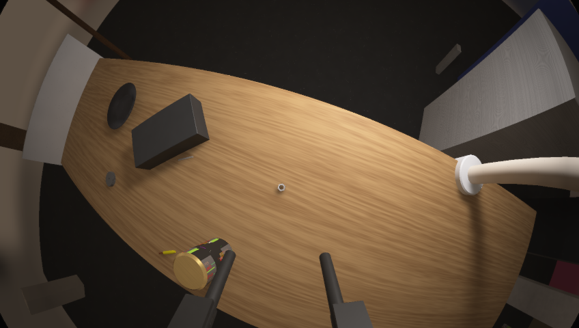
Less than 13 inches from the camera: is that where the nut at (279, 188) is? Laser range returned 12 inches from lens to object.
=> yes
